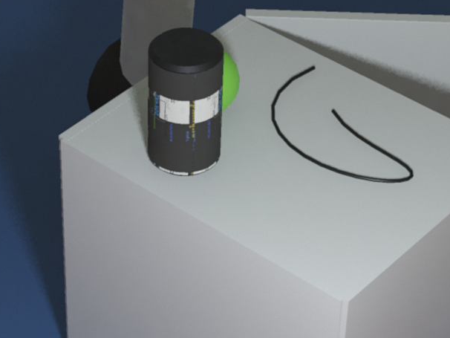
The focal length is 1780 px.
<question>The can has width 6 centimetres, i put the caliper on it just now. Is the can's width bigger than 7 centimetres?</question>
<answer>Nope.</answer>
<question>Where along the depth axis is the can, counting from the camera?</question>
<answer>Approximately 144 centimetres.</answer>
